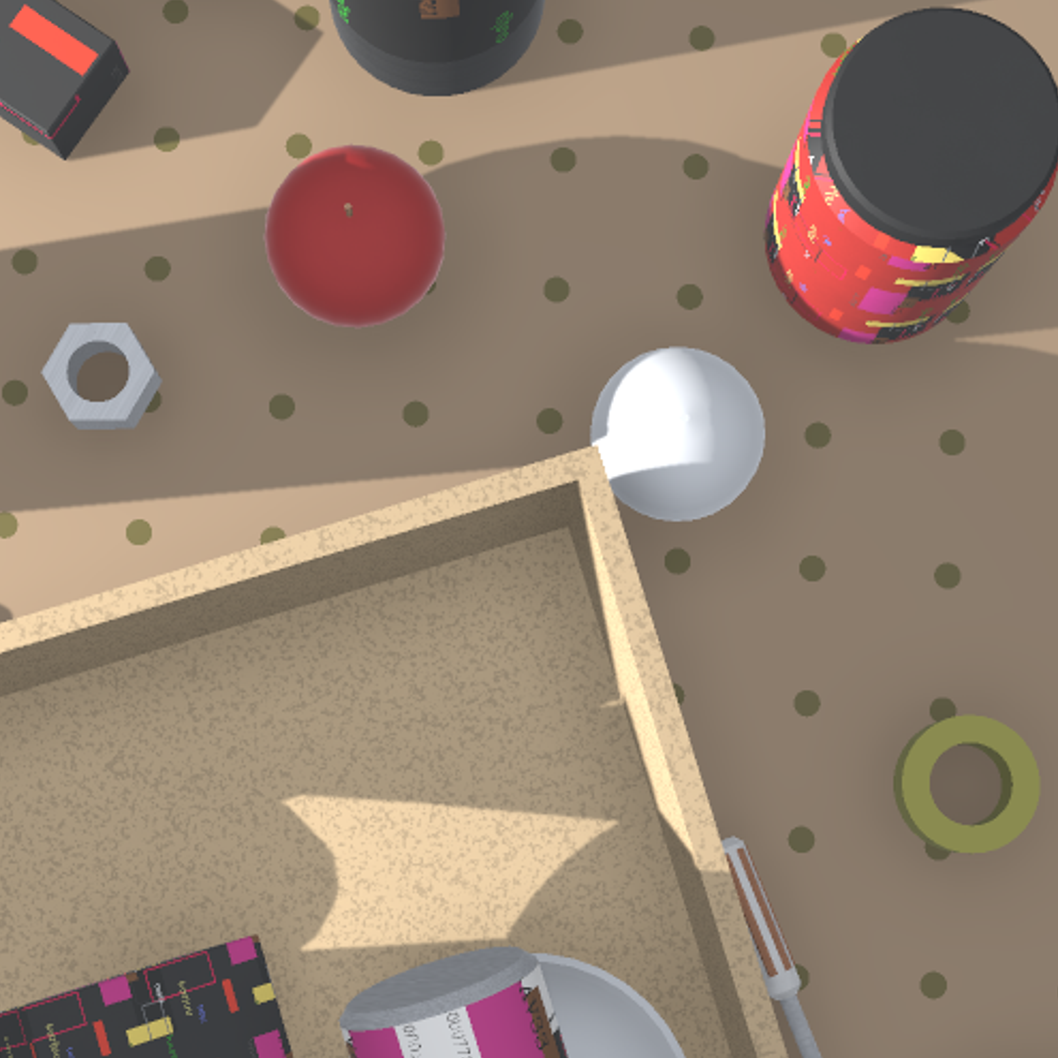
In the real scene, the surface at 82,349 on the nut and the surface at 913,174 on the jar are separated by 33.4 cm, point to point.
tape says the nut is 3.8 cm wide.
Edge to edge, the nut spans 3.8 cm.
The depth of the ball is 81.8 cm.
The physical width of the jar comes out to 8.1 cm.
